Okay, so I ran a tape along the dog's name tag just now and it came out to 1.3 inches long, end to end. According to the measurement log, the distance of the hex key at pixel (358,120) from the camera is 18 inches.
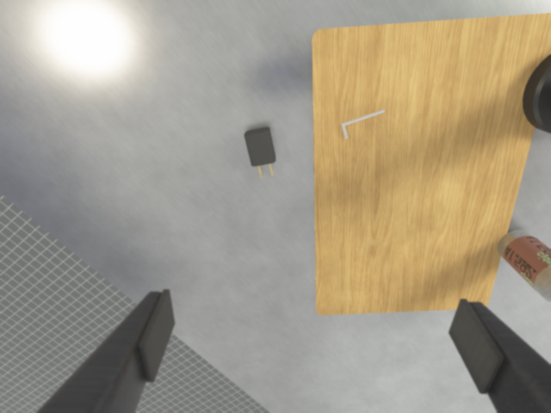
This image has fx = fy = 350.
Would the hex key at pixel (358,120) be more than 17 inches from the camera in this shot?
yep
